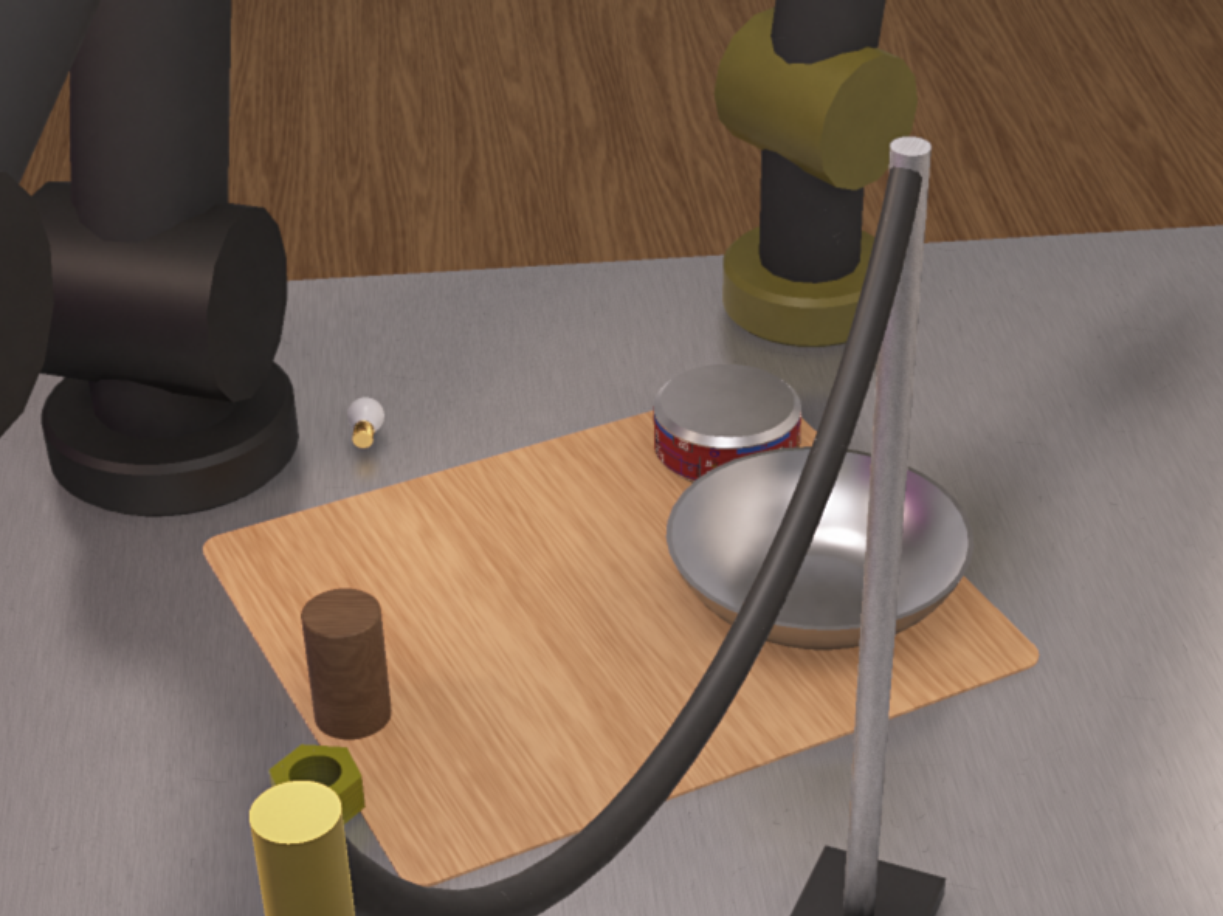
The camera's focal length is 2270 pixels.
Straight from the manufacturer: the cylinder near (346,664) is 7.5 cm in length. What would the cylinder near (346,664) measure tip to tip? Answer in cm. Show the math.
Actual size ≈ 7.5 cm, as given
So the length is 7.5 cm.
